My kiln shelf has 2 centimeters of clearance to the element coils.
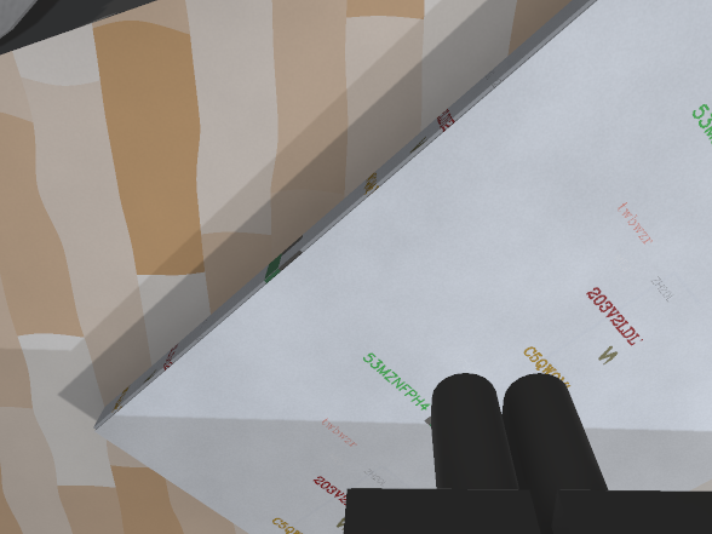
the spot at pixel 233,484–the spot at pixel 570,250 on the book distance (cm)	14.8
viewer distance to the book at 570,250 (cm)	18.3
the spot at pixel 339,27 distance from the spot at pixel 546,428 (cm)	12.3
